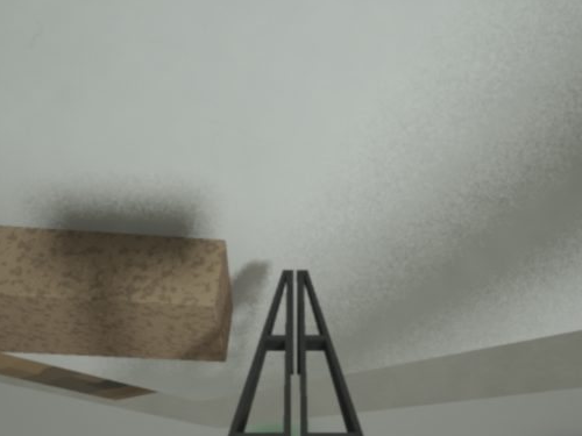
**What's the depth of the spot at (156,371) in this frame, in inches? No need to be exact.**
14

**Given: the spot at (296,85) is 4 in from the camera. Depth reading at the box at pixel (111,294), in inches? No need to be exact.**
5

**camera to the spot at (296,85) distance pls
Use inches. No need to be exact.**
4

